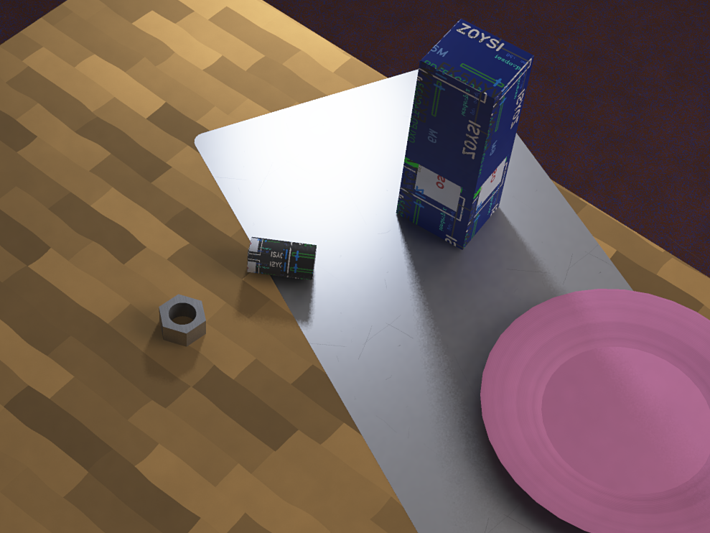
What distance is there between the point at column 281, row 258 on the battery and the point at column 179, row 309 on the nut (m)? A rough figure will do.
0.1
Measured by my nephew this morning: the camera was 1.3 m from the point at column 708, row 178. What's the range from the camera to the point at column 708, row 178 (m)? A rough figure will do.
1.3
